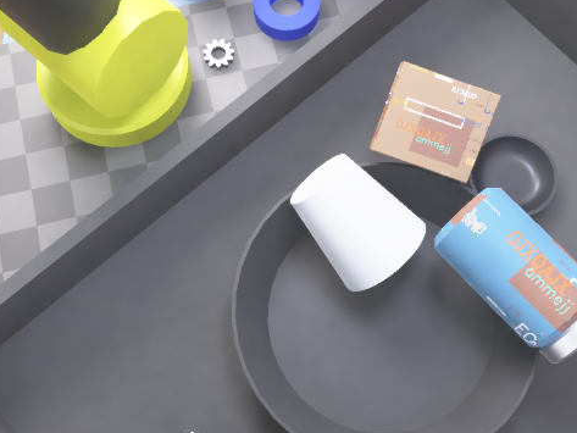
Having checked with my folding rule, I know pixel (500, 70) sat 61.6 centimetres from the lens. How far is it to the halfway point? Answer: 30.8 centimetres
